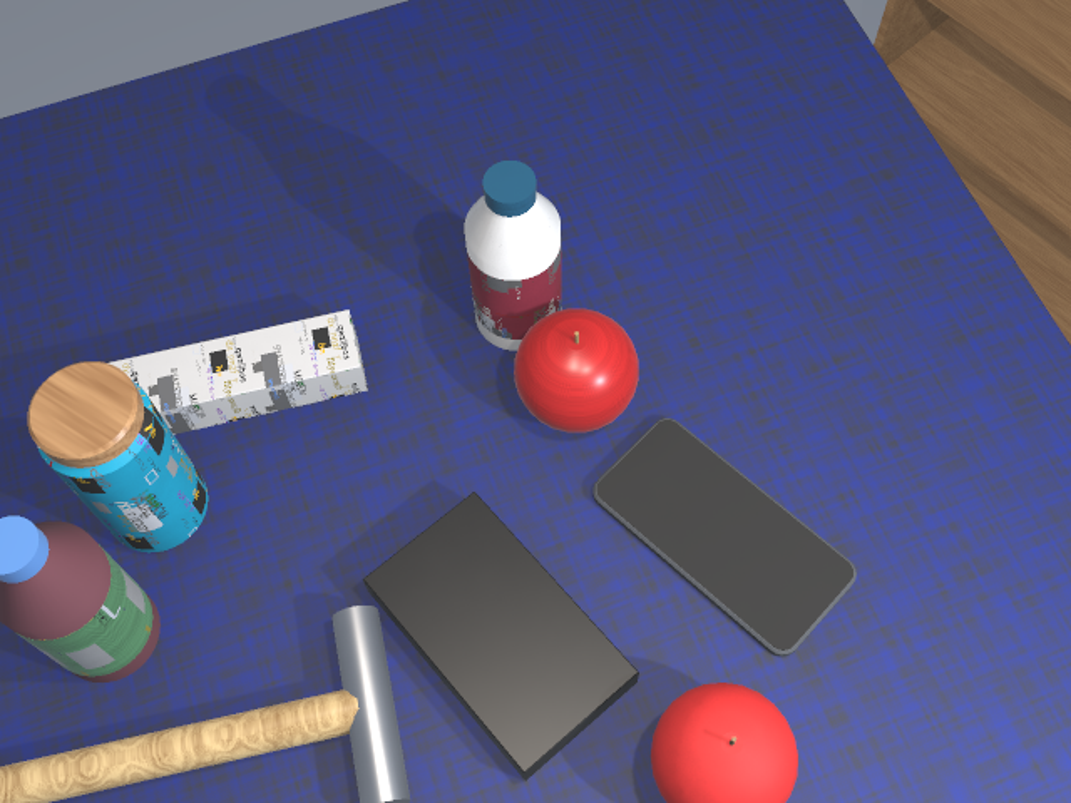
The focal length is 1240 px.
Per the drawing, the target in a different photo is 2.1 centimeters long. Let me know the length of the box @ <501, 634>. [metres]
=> 0.147 m
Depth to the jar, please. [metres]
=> 0.641 m
